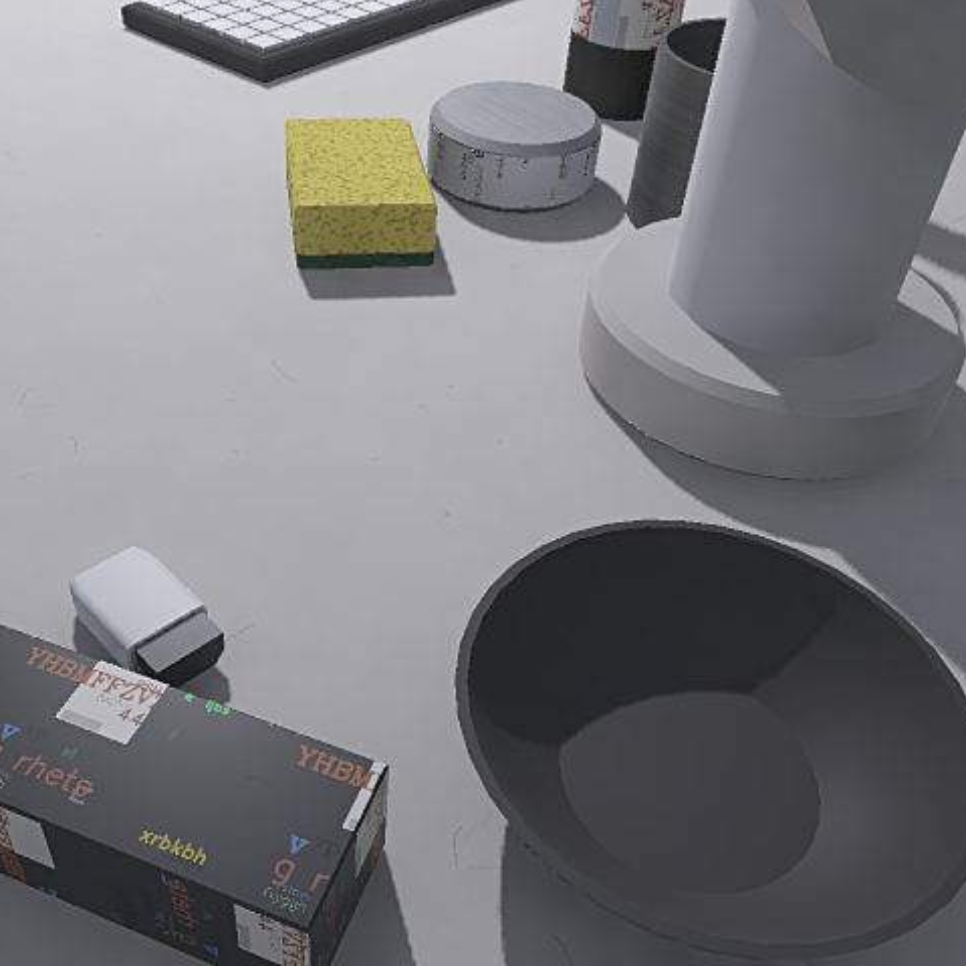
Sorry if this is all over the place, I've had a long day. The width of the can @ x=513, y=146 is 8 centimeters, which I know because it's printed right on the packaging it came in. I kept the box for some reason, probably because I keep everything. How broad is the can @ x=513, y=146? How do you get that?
Physical span = 8.0 cm (as stated)
Answer: 8.0 cm
